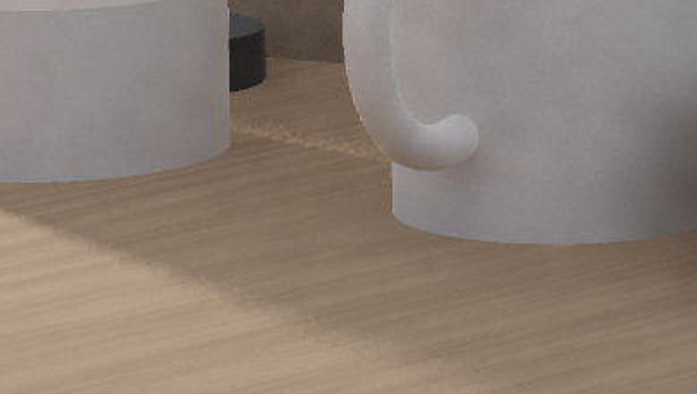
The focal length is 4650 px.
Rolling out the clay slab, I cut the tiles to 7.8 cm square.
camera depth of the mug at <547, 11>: 98.3 cm
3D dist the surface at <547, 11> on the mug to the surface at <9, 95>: 14.5 cm
